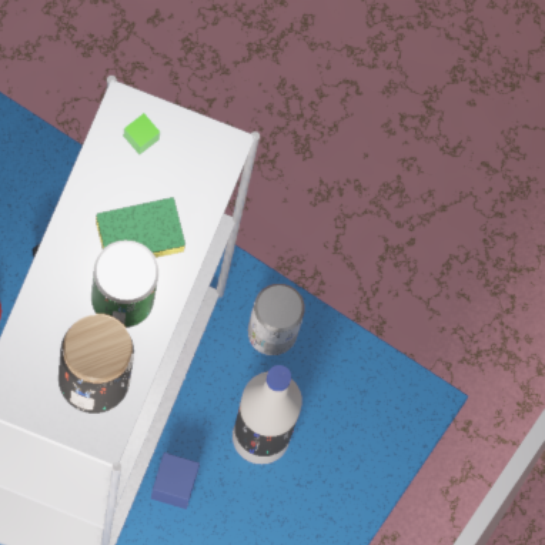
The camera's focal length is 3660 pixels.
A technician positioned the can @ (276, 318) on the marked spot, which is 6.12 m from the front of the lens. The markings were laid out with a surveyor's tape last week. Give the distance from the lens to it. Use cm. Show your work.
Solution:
Depth = 612.0 cm (as stated)
There's nothing to calculate: the depth is 612.0 cm.
